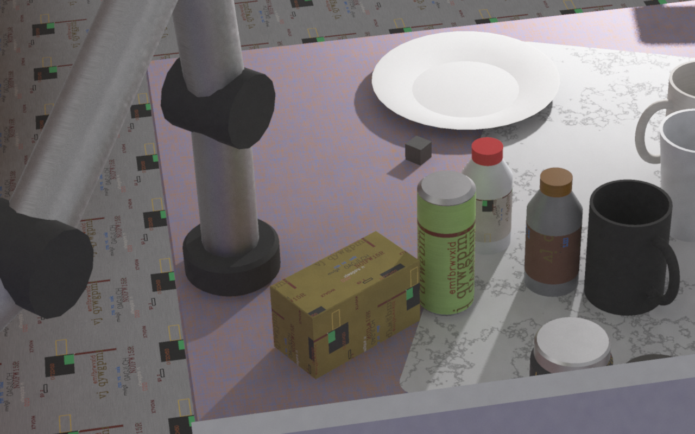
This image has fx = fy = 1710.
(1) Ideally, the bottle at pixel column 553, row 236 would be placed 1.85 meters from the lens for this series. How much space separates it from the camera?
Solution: 1.58 meters.
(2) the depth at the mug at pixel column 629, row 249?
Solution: 1.55 meters.
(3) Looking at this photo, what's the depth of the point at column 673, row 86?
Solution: 1.71 meters.
